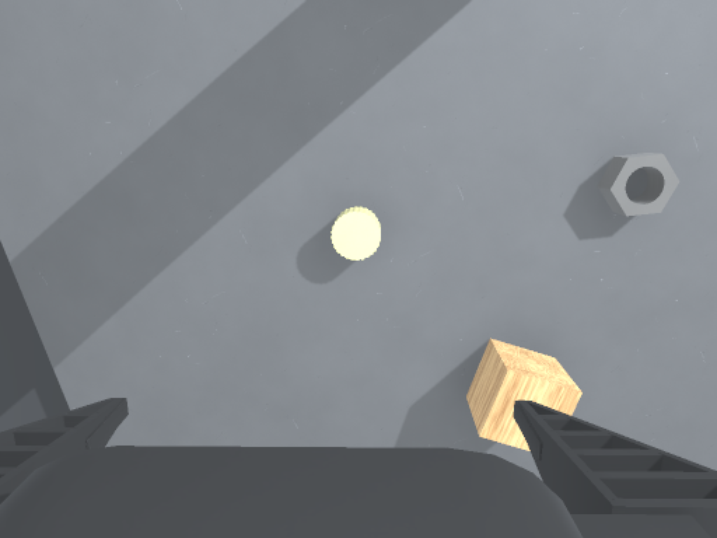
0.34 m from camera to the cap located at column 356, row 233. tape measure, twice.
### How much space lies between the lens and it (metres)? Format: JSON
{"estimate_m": 0.34}

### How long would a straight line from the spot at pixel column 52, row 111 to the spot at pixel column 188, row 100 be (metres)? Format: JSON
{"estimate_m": 0.099}

